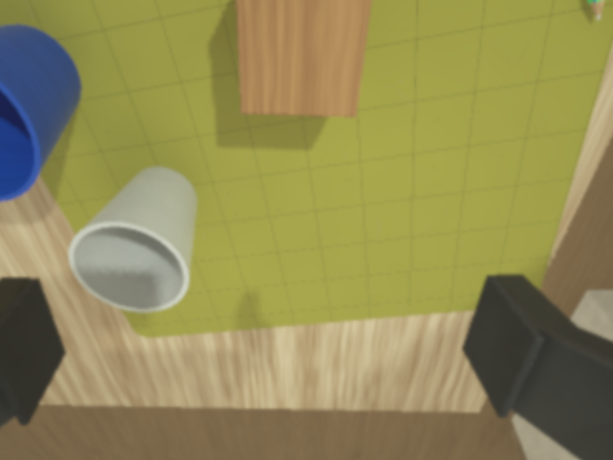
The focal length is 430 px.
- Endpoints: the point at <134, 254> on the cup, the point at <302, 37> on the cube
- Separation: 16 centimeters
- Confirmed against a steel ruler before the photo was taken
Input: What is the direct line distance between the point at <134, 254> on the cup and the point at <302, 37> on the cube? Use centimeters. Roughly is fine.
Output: 16 centimeters
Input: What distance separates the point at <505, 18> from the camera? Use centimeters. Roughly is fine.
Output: approx. 22 centimeters
